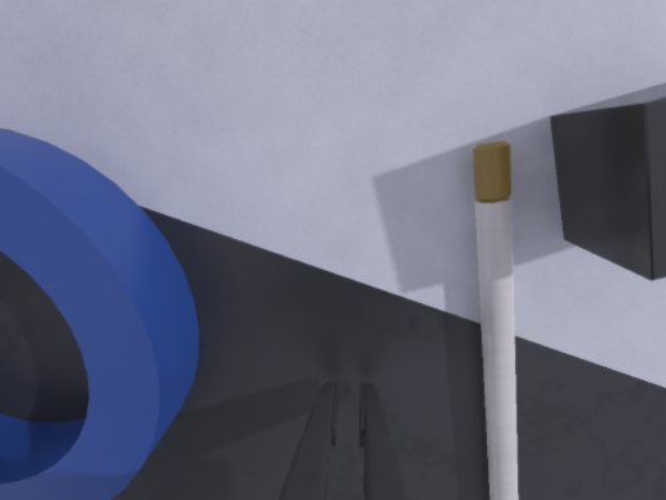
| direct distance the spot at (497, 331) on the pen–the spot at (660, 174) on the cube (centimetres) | 5.1 |
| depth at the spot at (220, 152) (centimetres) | 9.8 |
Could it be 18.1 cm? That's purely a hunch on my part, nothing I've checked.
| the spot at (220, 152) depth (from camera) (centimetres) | 9.8 |
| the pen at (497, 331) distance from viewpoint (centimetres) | 9.8 |
